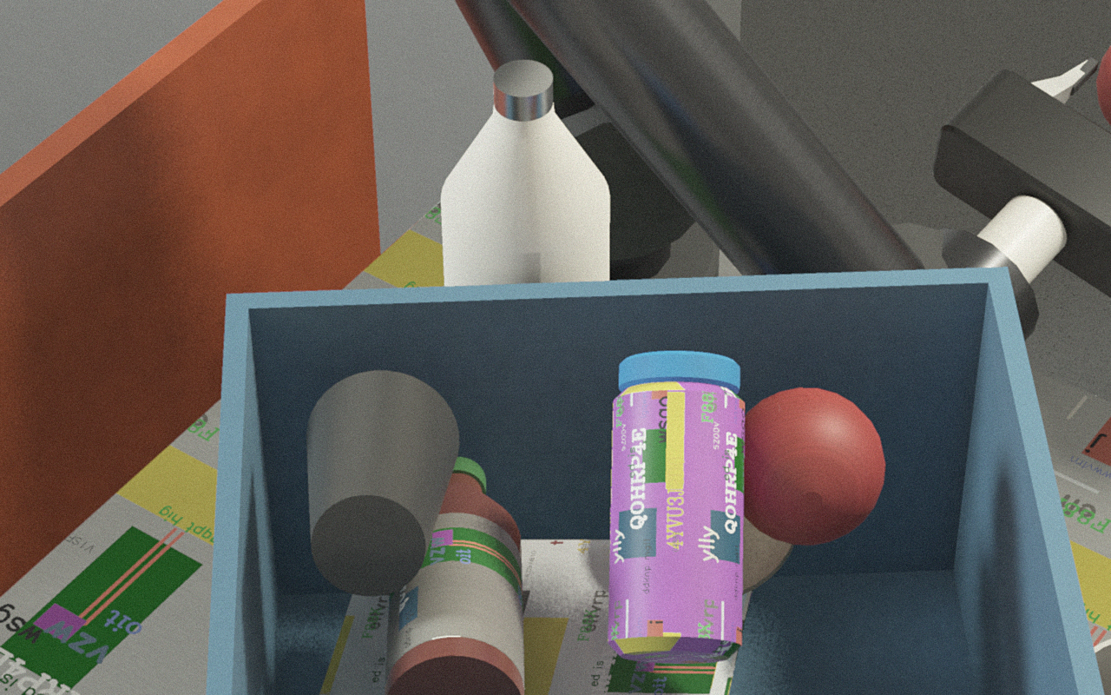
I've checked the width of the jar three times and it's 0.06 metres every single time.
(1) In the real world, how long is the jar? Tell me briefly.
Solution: Along its longest axis, the jar measures 0.14 metres.
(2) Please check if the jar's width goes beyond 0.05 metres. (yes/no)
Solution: Yes.
